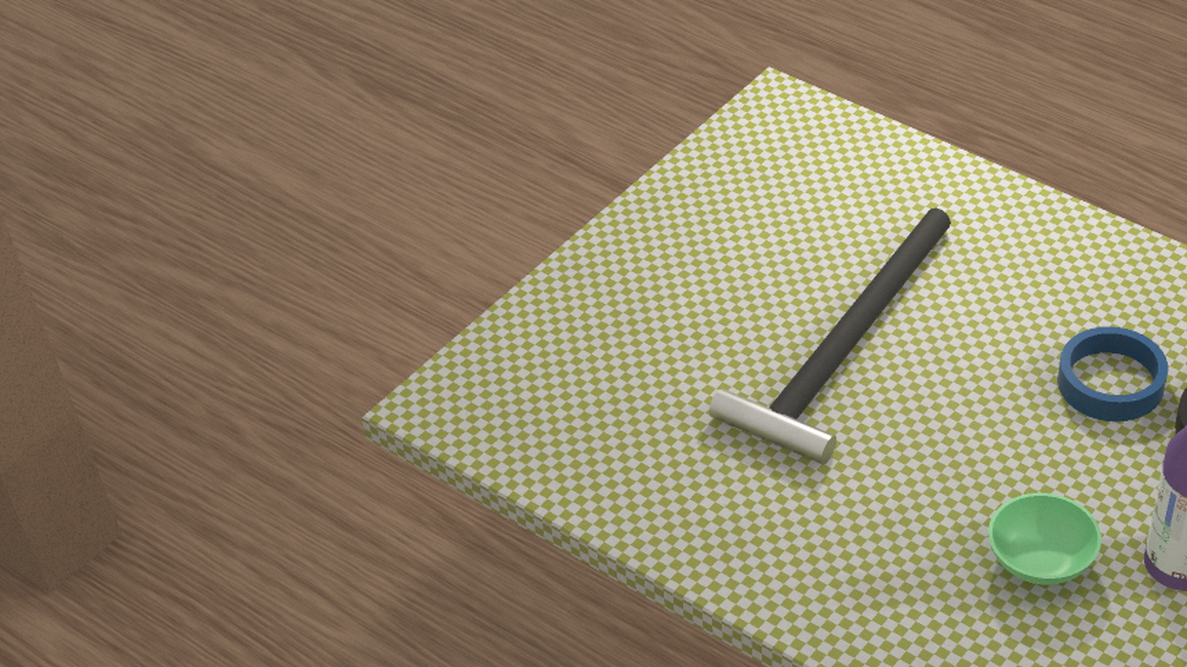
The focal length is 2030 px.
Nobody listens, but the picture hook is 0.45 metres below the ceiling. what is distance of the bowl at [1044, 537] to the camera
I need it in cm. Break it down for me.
True span ≈ 8.8 cm
Edges: (990, 538), (1100, 538)
Span in pixels = 1100 - 990 = 110 px
Distance from the camera = focal length · true span / span in pixels = 2030 · 8.8 / 110 = 162.4 cm
